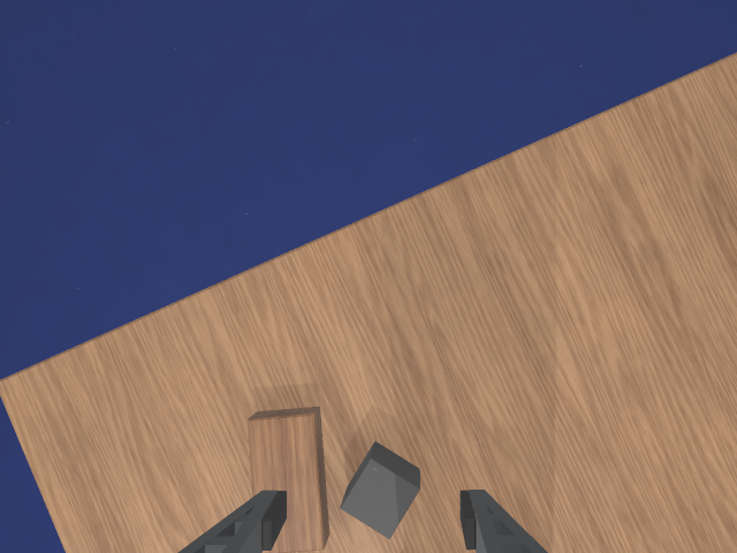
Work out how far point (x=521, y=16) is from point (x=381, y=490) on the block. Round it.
around 100cm
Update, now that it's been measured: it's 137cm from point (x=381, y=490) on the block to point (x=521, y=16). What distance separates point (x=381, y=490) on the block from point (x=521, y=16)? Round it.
137cm
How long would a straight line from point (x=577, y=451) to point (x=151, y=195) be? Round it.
around 132cm
